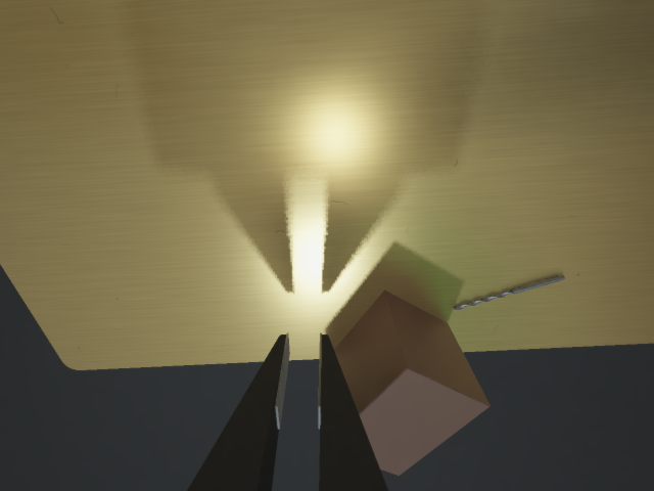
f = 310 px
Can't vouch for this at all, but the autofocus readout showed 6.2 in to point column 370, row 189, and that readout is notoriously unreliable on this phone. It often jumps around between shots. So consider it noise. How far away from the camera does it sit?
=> Approximately 5.6 in.
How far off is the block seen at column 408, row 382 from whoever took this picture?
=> Approximately 4.9 in.
